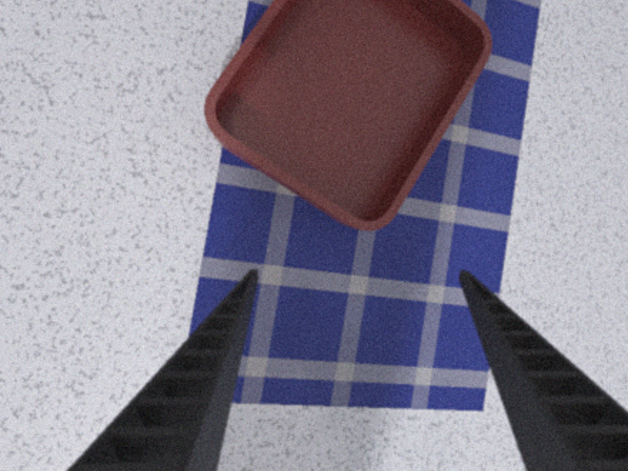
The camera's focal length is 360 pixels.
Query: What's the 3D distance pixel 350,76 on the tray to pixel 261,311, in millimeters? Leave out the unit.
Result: 166
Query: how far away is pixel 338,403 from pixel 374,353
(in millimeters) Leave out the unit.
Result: 40
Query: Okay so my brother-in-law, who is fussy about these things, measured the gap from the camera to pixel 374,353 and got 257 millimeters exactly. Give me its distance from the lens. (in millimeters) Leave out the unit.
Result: 257
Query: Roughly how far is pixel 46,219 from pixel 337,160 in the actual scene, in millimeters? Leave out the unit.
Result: 172
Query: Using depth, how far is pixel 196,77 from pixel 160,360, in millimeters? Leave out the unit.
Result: 173
